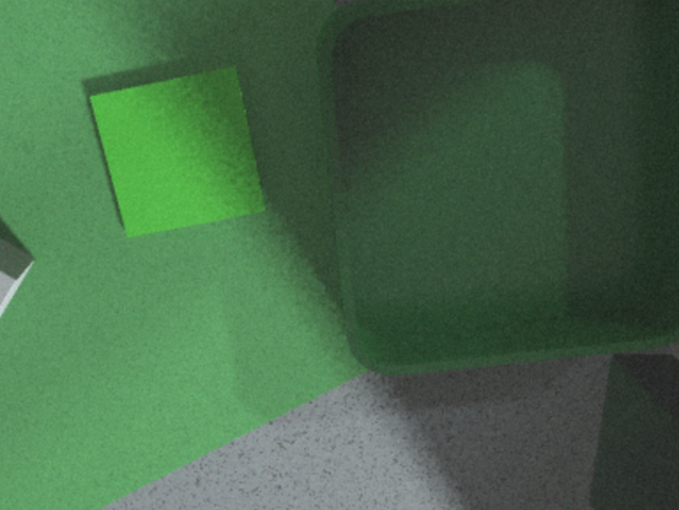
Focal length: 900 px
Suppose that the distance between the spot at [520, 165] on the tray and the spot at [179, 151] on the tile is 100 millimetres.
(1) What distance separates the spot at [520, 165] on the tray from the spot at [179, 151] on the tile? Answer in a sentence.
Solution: It comes to 100 millimetres.
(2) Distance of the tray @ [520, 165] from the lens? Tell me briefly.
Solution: 271 millimetres.
